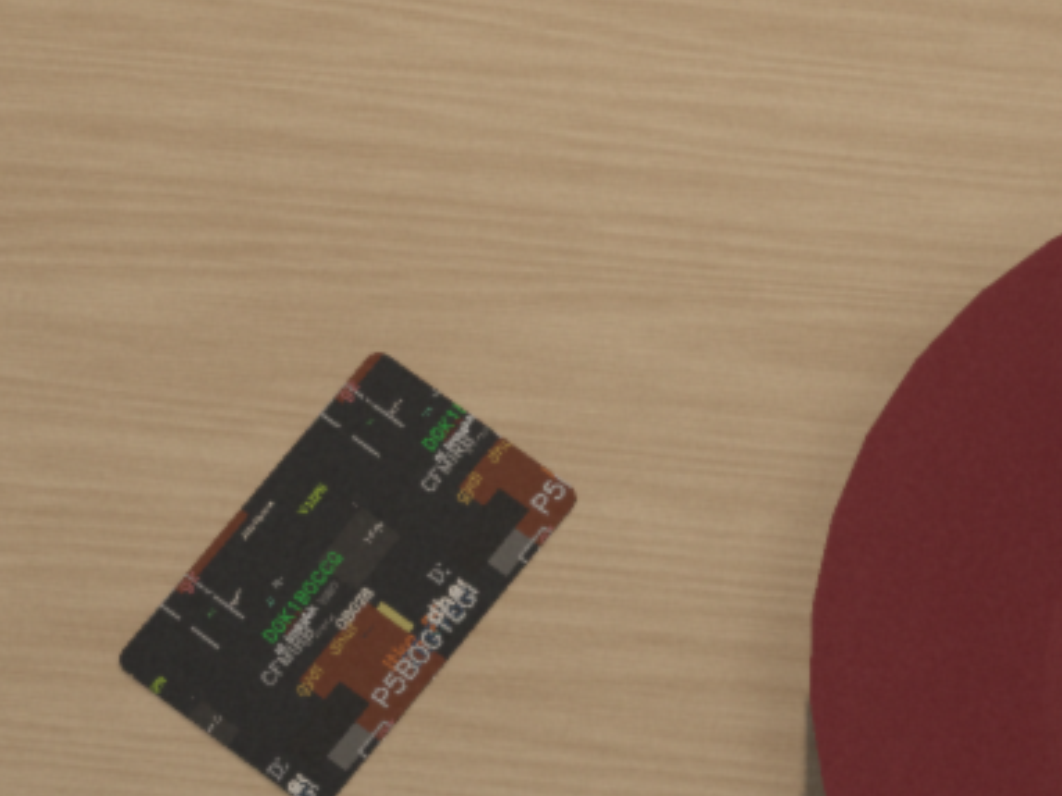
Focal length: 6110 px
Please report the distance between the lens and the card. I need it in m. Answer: Looks like 1.24 metres.
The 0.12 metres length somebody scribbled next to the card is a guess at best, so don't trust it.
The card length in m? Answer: 0.09 metres, roughly.
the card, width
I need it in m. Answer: Somewhere near 0.05 metres.
